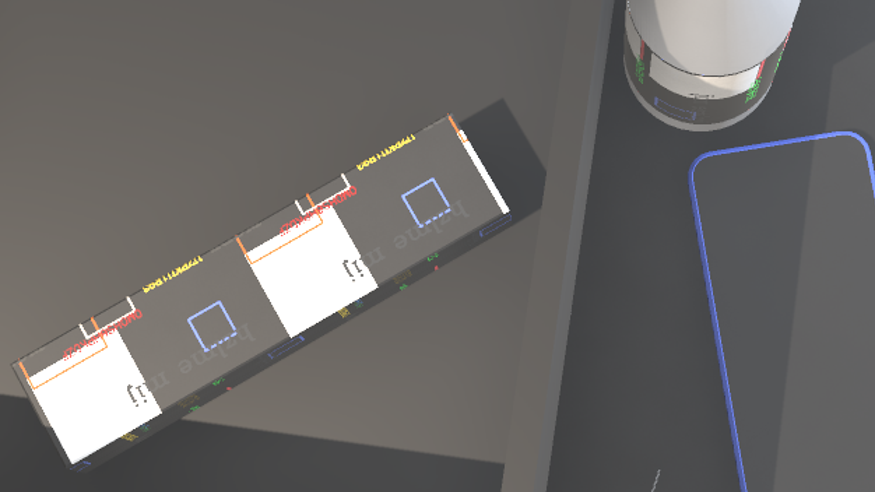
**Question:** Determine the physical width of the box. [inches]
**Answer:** roughly 2 inches

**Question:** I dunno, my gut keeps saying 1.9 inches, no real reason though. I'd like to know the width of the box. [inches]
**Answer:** roughly 2 inches

